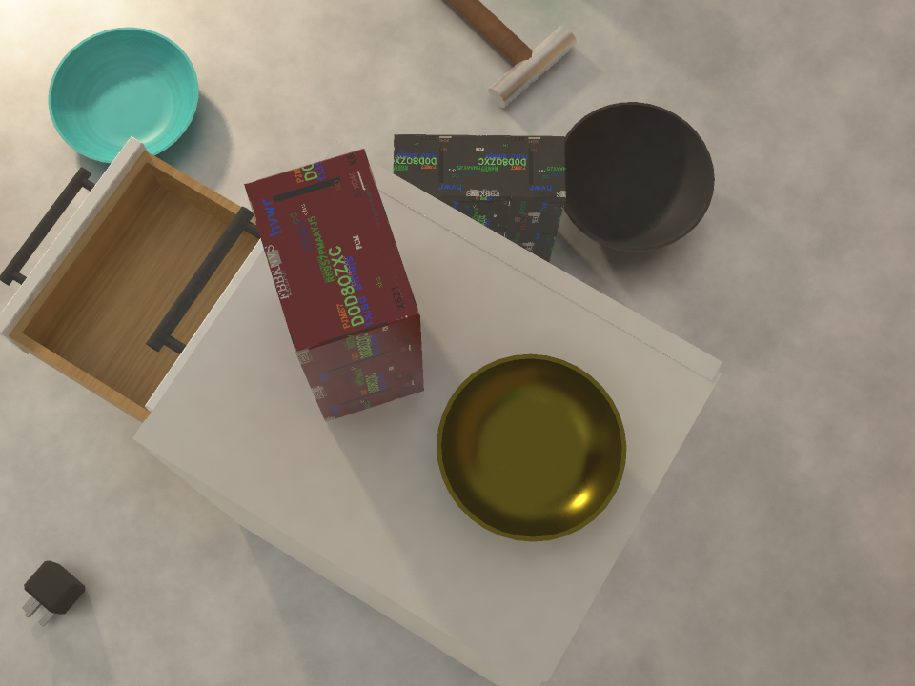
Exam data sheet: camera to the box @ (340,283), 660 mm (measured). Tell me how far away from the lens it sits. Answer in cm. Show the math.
Depth ≈ 66.0 cm (from the question)
There's nothing to calculate: the depth is 66.0 cm.
